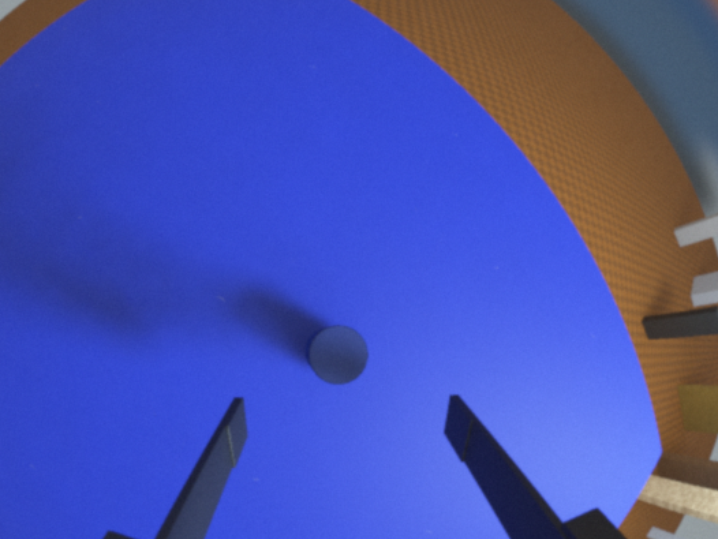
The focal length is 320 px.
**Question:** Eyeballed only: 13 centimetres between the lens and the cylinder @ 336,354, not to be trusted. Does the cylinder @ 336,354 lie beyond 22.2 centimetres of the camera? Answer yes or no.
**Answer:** No.

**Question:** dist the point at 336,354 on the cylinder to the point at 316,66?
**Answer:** 24.8 centimetres.

